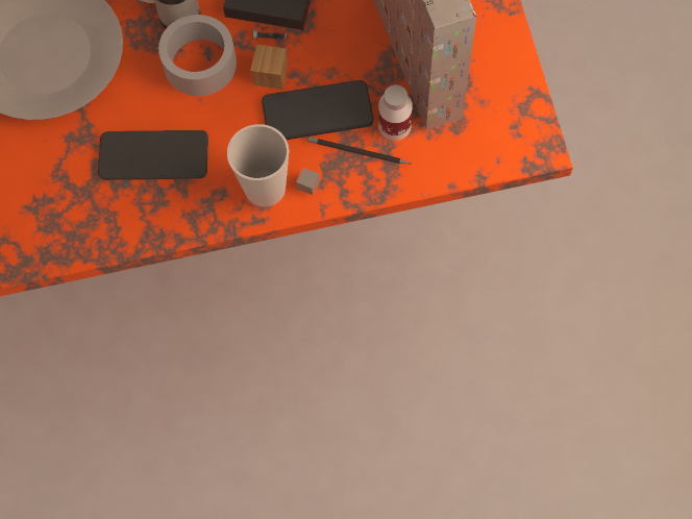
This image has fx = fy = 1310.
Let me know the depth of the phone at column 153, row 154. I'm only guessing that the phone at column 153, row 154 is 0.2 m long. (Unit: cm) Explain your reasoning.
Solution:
Physical size ≈ 14.2 cm
Endpoints: (99, 155), (207, 154)
Size in pixels = √((207 − 99)² + (155 − 154)²) = 108 px
Depth = focal length × physical size / size in pixels = 1310 × 14.2 / 108 = 172.2 cm
